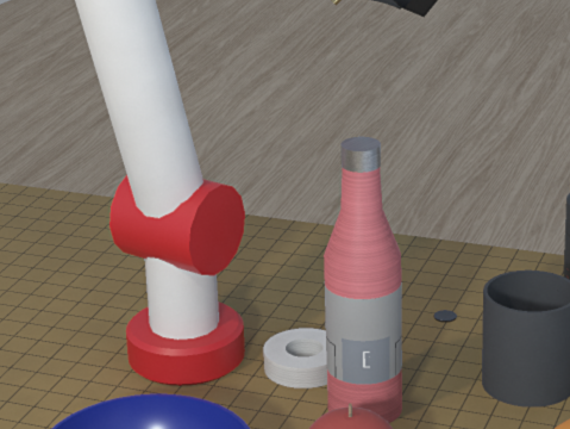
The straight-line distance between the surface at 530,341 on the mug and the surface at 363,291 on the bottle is 0.15 m.
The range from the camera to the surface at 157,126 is 1.28 m.
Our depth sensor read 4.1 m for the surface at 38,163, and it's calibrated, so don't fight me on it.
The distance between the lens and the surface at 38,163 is 4.1 m.
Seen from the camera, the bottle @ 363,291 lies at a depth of 1.25 m.
